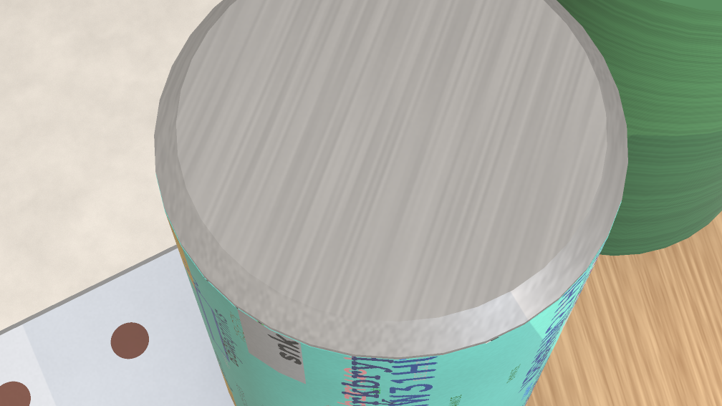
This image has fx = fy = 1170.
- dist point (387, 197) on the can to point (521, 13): 1.5 inches
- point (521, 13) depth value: 7.4 inches
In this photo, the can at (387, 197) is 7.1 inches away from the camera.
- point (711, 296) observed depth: 11.6 inches
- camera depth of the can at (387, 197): 7.1 inches
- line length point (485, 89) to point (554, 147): 0.6 inches
